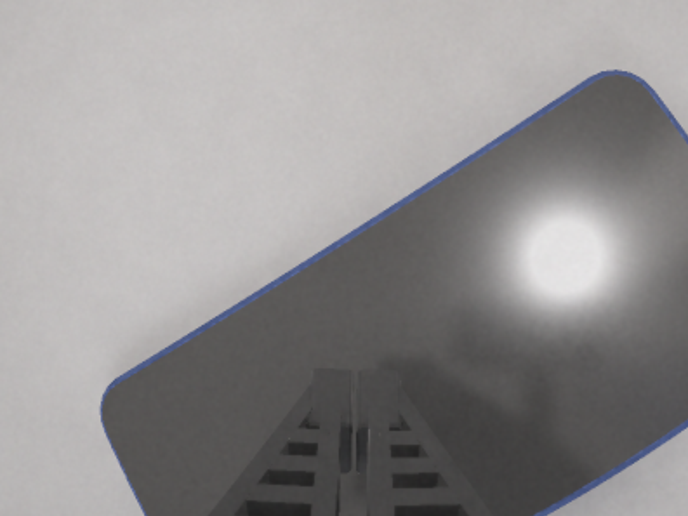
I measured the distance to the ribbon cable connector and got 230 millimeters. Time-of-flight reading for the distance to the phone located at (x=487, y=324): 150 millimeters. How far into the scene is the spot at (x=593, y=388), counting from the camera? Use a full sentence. Along the camera's viewing axis, the spot at (x=593, y=388) is 141 millimeters out.
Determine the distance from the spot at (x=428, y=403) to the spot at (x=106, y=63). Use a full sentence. The straight-line distance between the spot at (x=428, y=403) and the spot at (x=106, y=63) is 151 millimeters.
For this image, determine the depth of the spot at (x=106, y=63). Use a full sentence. Measured from the camera, the spot at (x=106, y=63) is 201 millimeters away.
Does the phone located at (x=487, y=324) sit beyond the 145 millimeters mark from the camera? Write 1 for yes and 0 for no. 1
